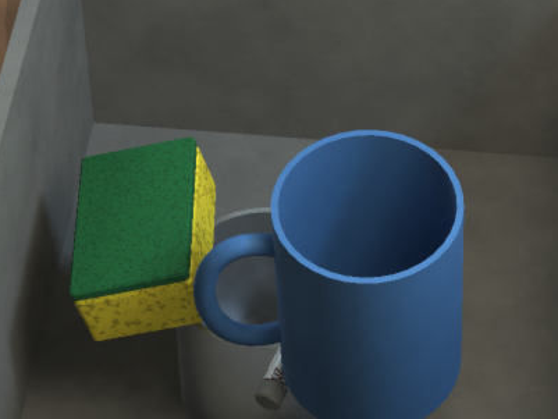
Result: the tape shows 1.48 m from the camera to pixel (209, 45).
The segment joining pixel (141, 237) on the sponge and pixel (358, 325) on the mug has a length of 0.16 m.
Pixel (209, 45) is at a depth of 1.48 m.
